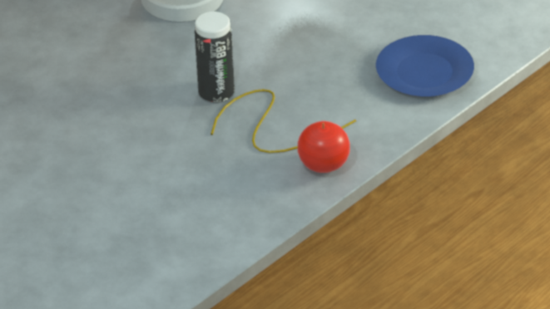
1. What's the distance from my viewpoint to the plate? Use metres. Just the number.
3.62
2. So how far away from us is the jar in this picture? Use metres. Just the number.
3.49
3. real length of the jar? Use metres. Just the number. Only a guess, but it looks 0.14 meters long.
0.15
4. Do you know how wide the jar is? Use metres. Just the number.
0.06
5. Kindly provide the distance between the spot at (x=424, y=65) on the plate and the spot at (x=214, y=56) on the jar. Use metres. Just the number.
0.37
